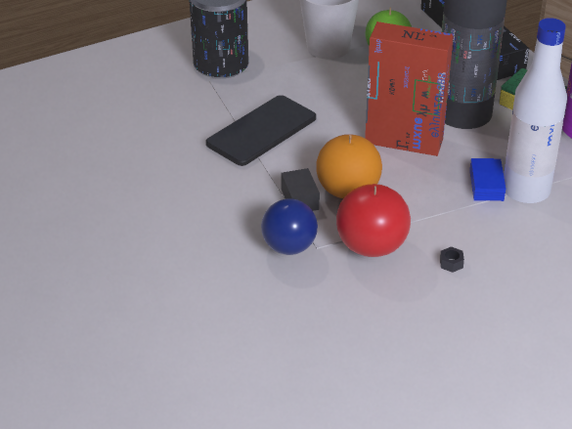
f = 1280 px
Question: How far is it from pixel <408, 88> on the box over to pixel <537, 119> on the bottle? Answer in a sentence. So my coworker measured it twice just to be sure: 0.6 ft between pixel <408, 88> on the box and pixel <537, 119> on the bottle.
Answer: It's 0.6 ft.

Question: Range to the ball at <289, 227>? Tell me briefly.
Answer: 4.9 ft.

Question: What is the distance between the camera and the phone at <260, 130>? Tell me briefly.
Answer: Depth: 5.6 ft.

